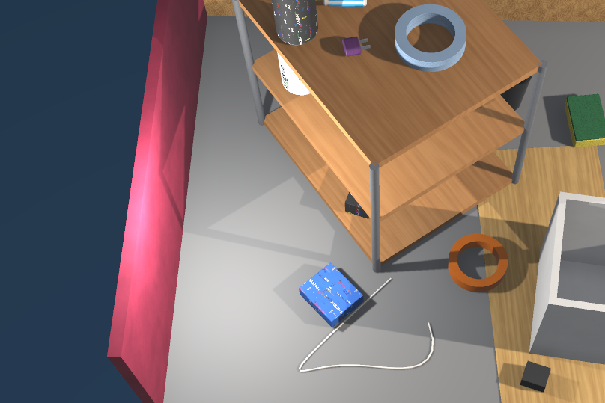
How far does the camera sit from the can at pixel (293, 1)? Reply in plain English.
The z-distance from the camera to the can at pixel (293, 1) is 1.42 meters.

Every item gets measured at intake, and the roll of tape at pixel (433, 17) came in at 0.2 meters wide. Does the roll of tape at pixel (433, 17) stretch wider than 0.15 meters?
yes

